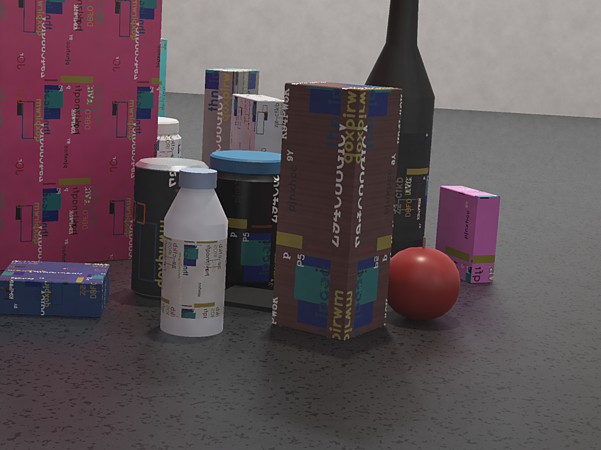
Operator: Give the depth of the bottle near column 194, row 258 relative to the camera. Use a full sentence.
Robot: The distance between the lens and the bottle near column 194, row 258 is 87.4 centimeters.
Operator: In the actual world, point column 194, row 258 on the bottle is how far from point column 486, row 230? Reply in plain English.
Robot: Straight-line distance, point column 194, row 258 on the bottle to point column 486, row 230: 37.6 centimeters.
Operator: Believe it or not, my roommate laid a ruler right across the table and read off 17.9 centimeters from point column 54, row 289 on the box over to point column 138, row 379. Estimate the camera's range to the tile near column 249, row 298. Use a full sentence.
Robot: The z-distance from the camera to the tile near column 249, row 298 is 100.6 centimeters.
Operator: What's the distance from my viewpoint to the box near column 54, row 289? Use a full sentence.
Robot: The distance between the lens and the box near column 54, row 289 is 92 centimeters.
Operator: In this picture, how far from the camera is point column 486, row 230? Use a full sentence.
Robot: Relative to the camera, point column 486, row 230 sits at a depth of 113.5 centimeters.
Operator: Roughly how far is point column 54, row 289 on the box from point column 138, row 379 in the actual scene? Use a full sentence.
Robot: The 3D distance between point column 54, row 289 on the box and point column 138, row 379 comes to 17.9 centimeters.
